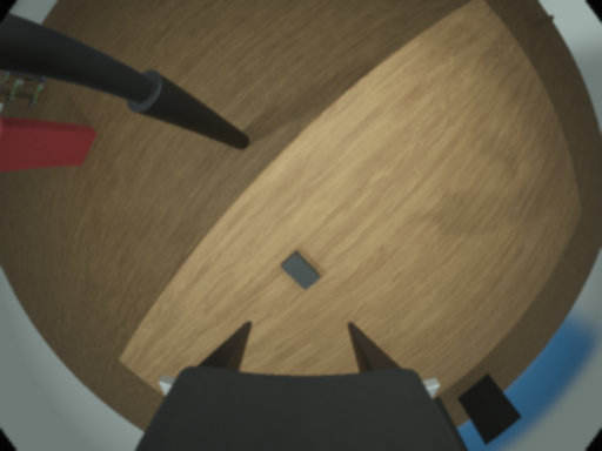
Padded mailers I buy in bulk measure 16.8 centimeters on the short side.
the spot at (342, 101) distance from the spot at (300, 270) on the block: 29.6 centimeters.
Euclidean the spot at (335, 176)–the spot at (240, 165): 87.7 centimeters.
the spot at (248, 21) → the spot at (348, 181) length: 131.6 centimeters.
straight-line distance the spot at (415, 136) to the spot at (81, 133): 178 centimeters.
